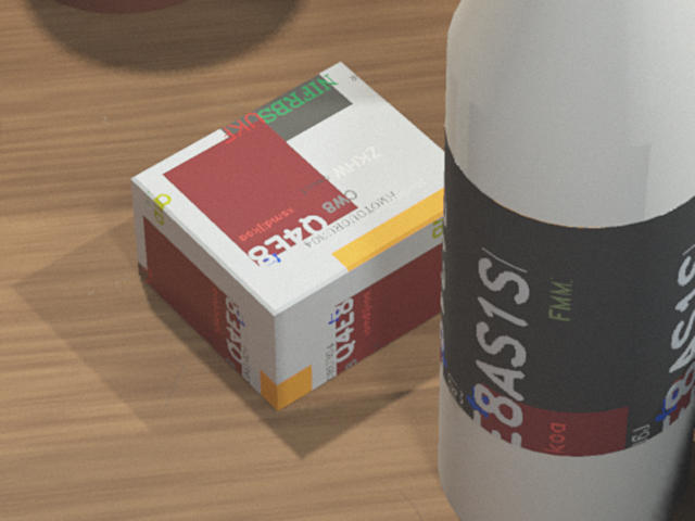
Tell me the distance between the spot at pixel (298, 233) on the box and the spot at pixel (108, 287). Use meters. 0.063
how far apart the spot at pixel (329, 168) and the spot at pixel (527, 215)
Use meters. 0.127
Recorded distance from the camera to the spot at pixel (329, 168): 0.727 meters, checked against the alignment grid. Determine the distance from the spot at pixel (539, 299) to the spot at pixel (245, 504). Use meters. 0.105
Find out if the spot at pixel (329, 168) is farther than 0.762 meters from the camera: No.
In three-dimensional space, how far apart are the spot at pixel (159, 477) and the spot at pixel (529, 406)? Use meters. 0.097
